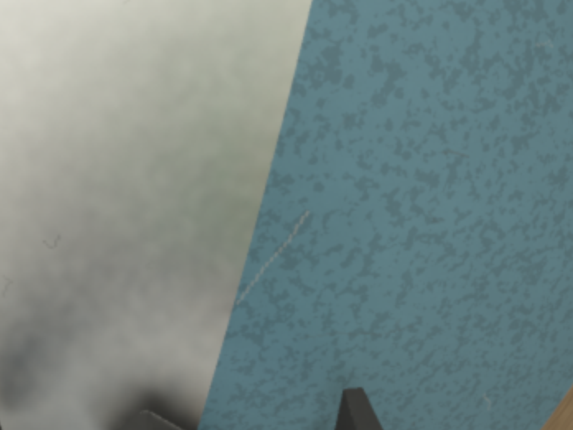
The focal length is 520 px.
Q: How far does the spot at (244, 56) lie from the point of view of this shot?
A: Roughly 103 mm.
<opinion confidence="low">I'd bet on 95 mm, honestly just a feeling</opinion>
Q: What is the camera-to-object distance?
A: The spot at (244, 56) sits about 103 mm away.
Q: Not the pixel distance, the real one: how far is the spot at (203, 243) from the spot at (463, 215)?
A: 68 mm or so.
